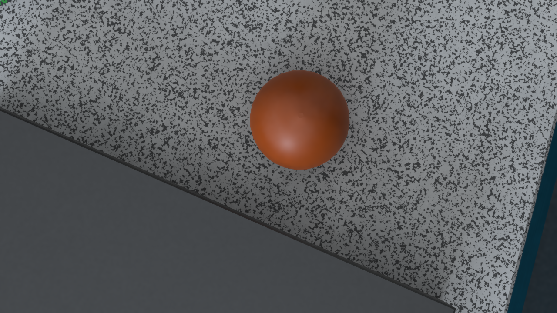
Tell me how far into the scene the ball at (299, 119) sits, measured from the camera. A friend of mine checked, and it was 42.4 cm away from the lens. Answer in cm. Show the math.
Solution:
Distance = 42.4 cm (your figure)
So the depth is 42.4 cm.
